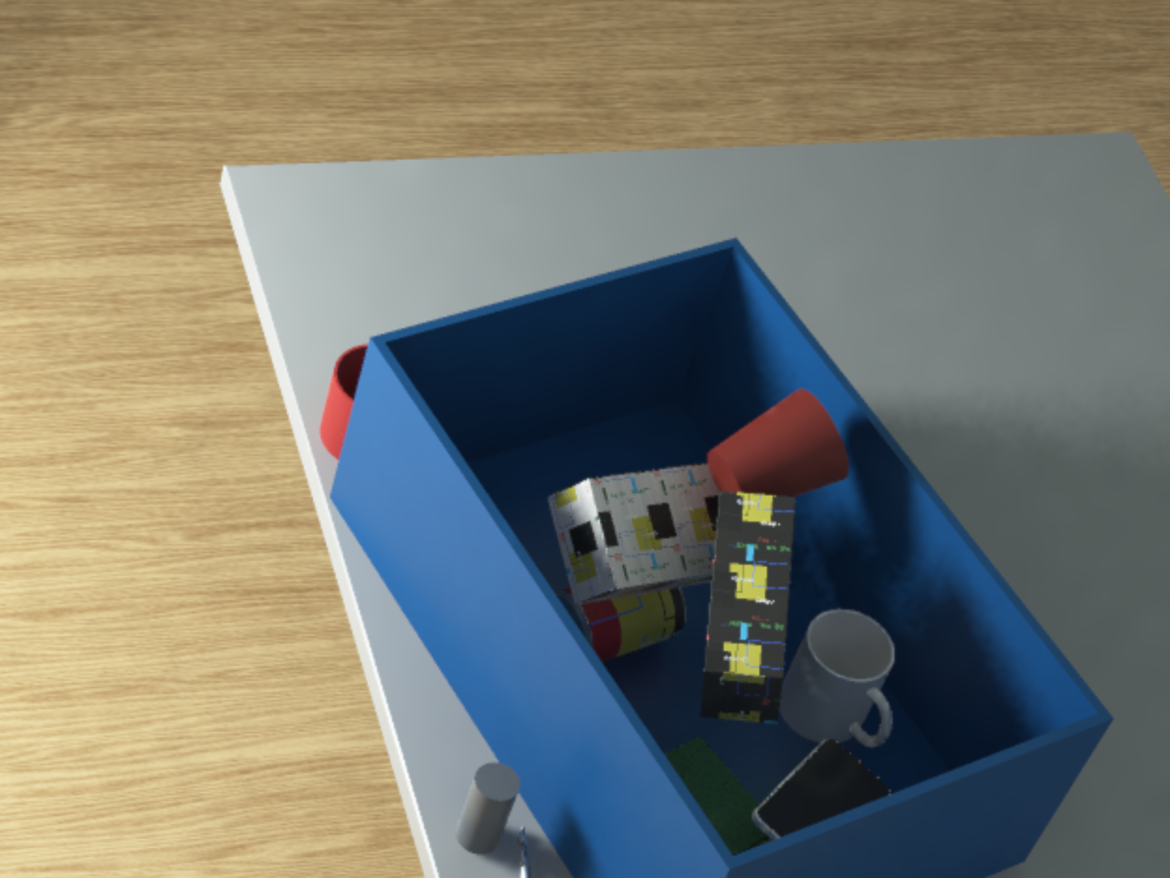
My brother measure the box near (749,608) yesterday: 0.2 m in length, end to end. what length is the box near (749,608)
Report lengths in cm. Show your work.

Actual size: about 20.0 cm (your figure)
No estimate is needed, so the answer is 20.0 cm.
